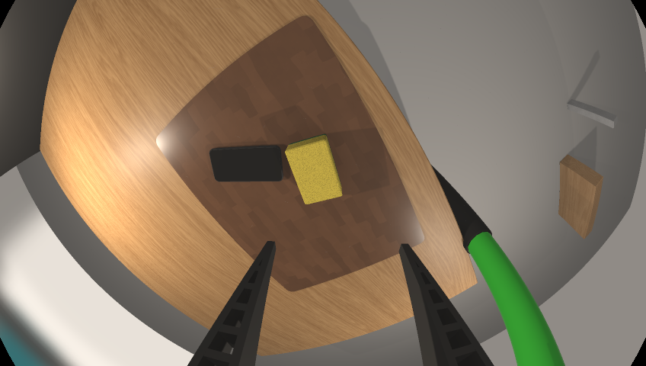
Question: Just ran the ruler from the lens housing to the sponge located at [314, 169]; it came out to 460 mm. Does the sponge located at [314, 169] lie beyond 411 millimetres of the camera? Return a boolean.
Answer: true

